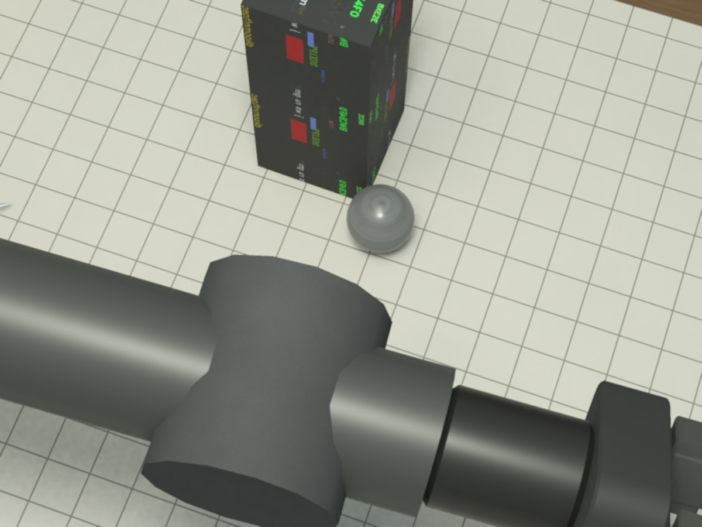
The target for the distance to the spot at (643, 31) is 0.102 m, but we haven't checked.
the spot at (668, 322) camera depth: 0.861 m
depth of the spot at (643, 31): 0.939 m
